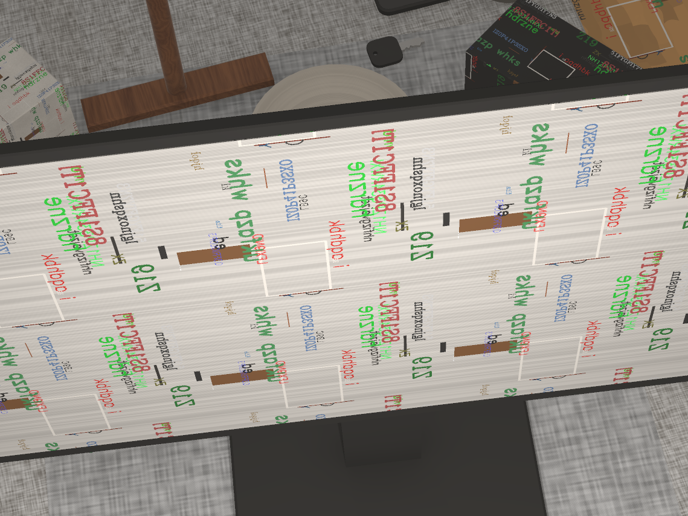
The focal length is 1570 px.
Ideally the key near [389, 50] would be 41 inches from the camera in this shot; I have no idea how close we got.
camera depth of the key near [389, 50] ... 52 inches.
